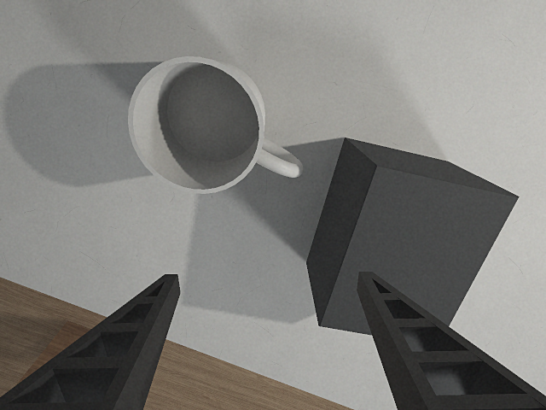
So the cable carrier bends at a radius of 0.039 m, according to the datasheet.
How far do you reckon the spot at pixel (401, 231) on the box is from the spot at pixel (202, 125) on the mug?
0.174 m
